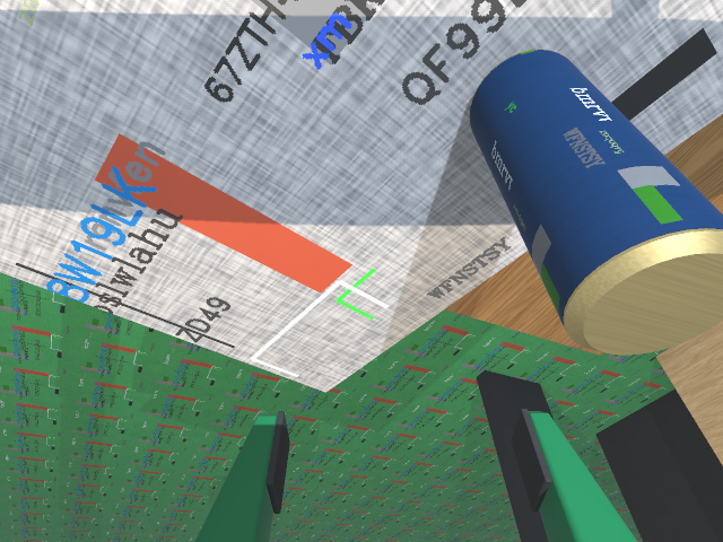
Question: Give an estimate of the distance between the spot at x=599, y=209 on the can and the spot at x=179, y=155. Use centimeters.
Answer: approximately 19.7 cm

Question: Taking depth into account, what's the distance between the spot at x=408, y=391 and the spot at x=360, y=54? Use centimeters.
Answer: approximately 180 cm

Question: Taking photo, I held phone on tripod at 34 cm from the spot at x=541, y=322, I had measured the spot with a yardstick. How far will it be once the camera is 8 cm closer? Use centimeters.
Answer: 26 cm

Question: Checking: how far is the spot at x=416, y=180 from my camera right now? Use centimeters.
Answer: approximately 24.3 cm

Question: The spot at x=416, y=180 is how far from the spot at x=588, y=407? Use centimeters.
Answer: approximately 209.5 cm

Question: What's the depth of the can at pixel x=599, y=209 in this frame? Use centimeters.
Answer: approximately 12.6 cm

